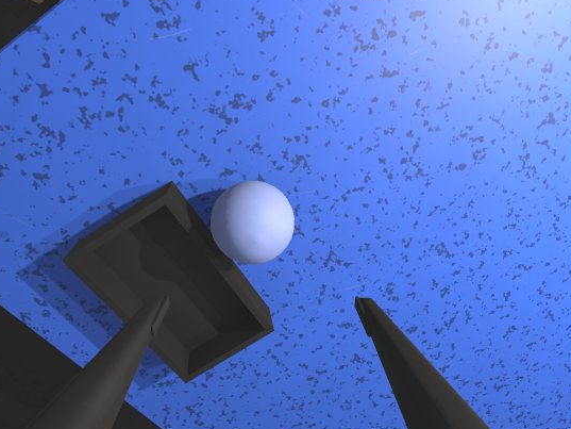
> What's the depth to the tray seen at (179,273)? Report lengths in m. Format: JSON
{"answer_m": 0.33}
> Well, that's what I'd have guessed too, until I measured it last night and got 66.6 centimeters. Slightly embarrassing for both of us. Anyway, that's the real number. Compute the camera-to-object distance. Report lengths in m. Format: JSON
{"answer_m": 0.666}
